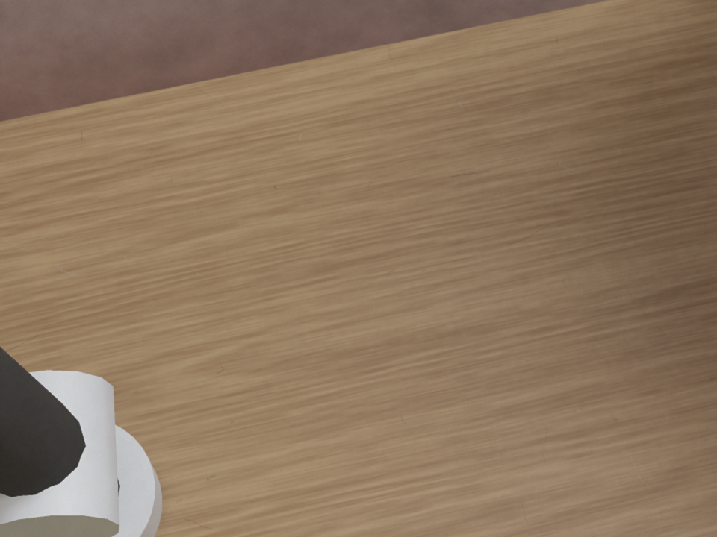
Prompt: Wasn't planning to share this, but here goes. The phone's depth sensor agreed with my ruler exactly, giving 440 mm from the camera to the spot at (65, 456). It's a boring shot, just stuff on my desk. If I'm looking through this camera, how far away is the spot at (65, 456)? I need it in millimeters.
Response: 440 mm

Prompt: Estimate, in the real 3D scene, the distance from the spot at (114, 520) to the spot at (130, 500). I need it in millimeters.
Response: 49 mm

